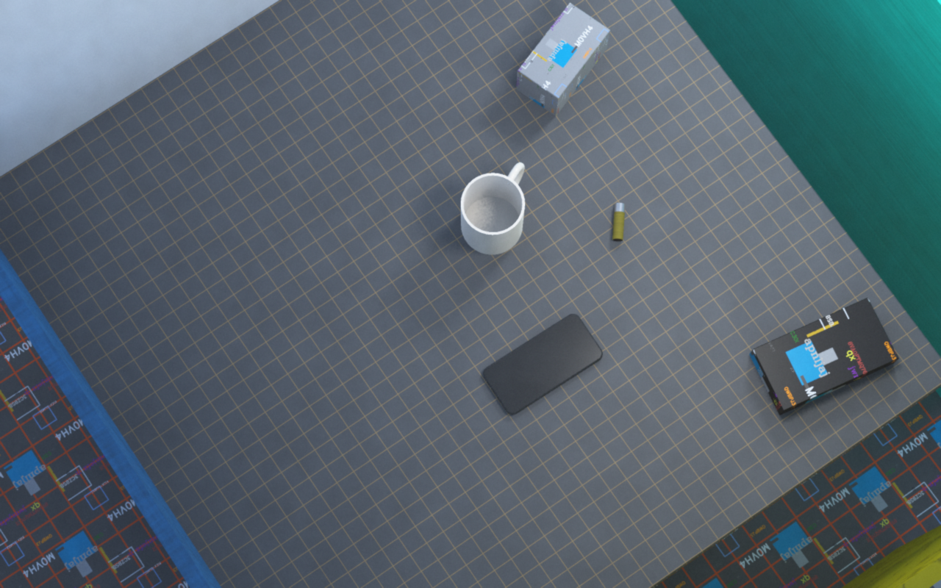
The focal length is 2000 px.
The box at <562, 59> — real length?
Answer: 0.14 m
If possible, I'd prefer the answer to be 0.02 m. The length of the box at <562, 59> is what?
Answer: 0.14 m
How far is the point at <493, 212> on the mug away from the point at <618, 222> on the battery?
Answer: 0.17 m
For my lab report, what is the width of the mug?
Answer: 0.08 m
